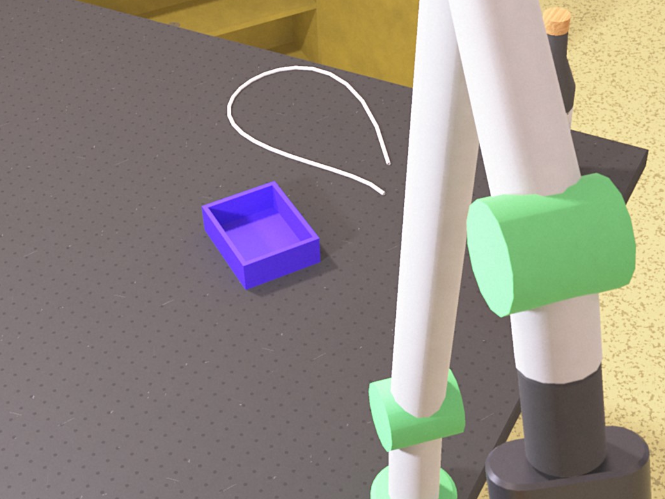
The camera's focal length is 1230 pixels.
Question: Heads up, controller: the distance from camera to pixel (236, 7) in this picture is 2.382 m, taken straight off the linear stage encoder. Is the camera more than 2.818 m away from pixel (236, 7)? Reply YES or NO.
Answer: NO

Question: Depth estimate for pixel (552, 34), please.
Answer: 1.06 m

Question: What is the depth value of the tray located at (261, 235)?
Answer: 1.129 m

